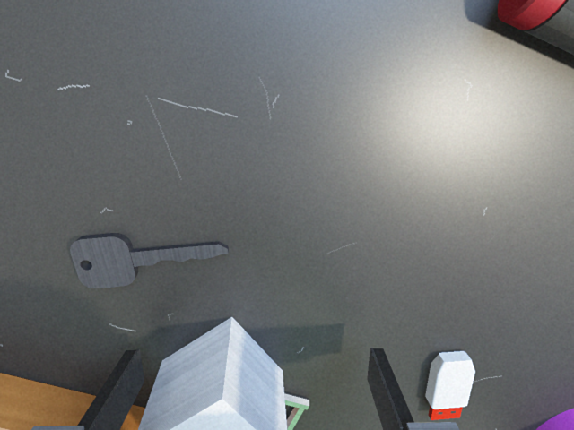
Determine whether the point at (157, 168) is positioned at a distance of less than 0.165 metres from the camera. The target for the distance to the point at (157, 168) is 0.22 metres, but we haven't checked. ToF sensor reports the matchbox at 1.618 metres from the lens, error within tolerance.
Yes
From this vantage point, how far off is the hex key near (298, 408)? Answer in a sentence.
It's 0.15 metres away.
